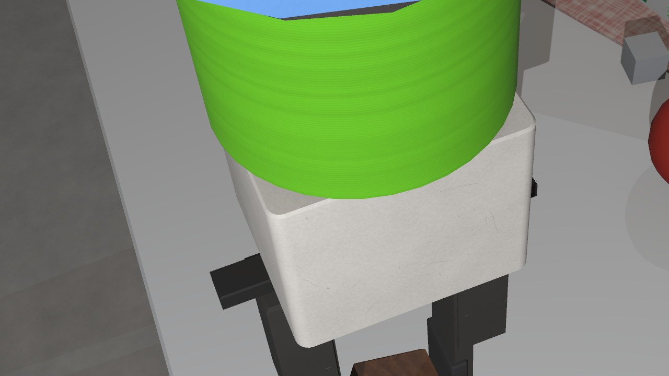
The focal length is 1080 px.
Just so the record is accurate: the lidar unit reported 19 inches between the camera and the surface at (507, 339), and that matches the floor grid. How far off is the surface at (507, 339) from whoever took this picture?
19 inches

